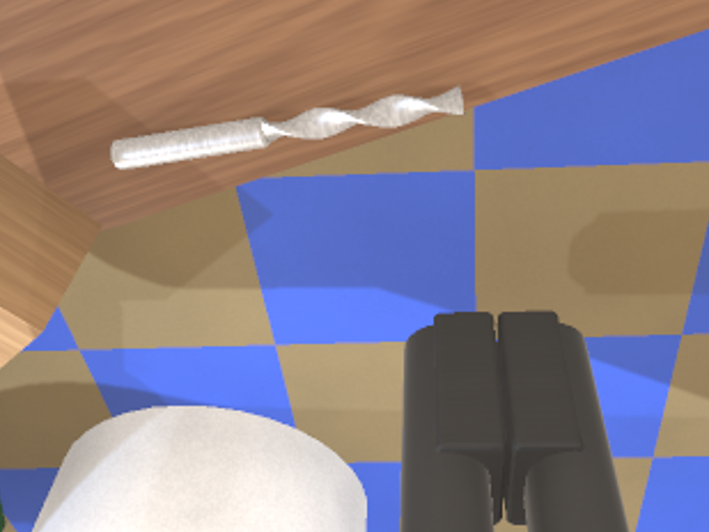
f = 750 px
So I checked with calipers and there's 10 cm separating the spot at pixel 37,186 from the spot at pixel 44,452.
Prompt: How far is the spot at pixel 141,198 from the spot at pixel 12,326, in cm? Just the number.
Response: 3.6

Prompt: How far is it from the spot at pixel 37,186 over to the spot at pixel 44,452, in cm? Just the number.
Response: 10

